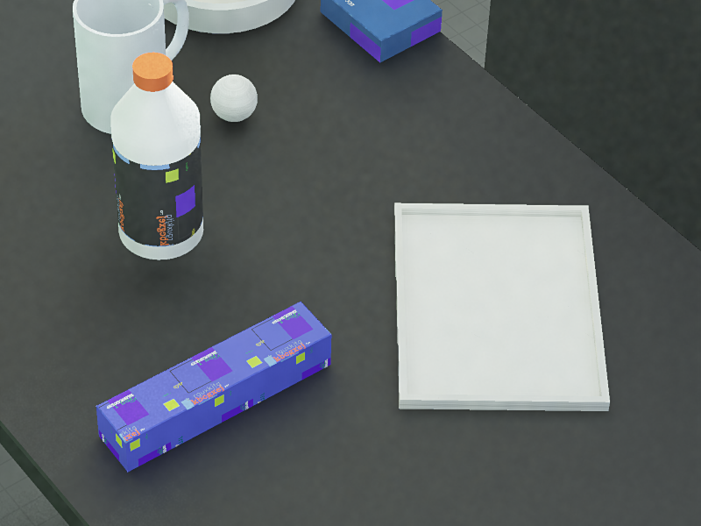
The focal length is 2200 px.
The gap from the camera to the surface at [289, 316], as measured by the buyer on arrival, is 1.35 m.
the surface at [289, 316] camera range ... 1.35 m
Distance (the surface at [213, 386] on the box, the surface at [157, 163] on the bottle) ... 0.15 m
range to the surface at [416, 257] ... 1.42 m
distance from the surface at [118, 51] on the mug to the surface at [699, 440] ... 0.45 m
